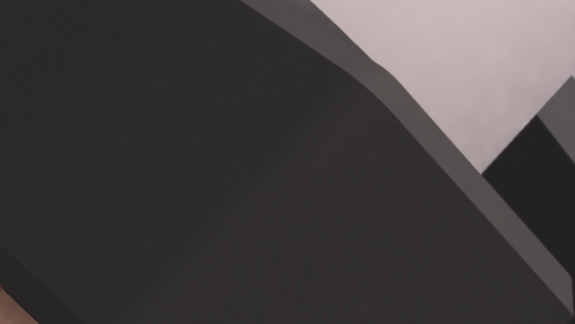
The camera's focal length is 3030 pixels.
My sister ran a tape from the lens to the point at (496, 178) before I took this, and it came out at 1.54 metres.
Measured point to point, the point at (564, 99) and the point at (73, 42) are 0.324 metres apart.
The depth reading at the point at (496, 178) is 1.54 metres.
